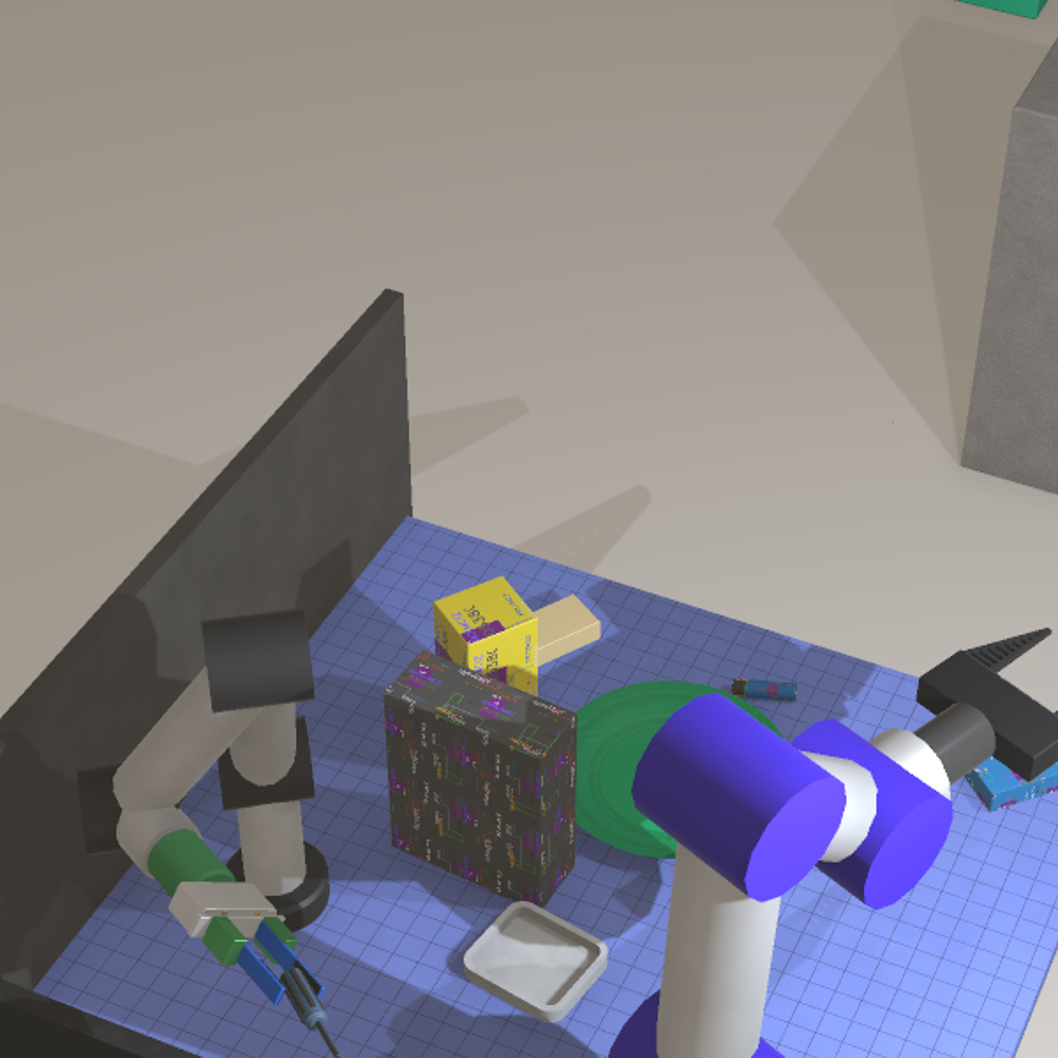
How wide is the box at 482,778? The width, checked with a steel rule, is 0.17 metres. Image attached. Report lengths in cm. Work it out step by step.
Real span = 17.0 cm (your figure)
There's nothing to calculate: the width is 17.0 cm.
